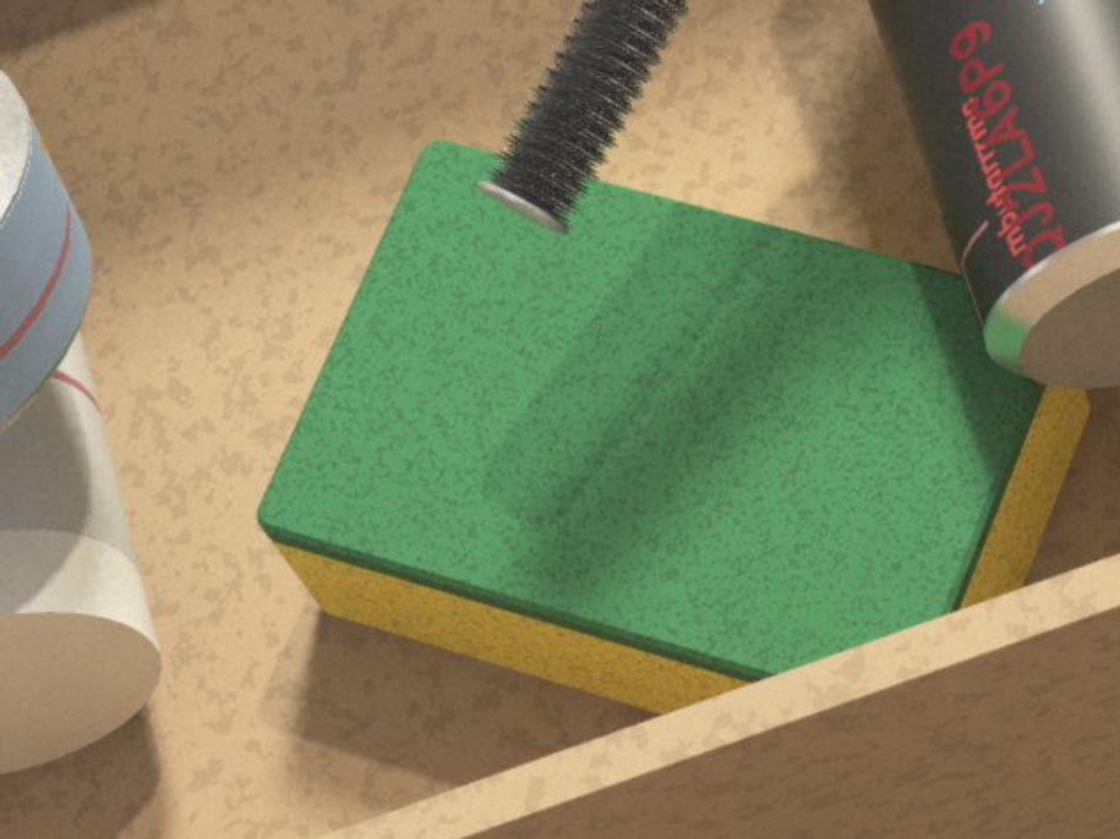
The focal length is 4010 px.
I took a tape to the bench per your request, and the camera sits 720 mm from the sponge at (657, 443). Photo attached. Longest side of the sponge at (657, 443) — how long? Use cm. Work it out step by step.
Distance = 72.0 cm (as stated)
Edges: (331, 349), (1030, 560)
Apparent span = sqrt((1030 - 331)**2 + (560 - 349)**2) = 730 px
Real span = distance * apparent span / focal length = 72.0 * 730 / 4010 = 13.1 cm
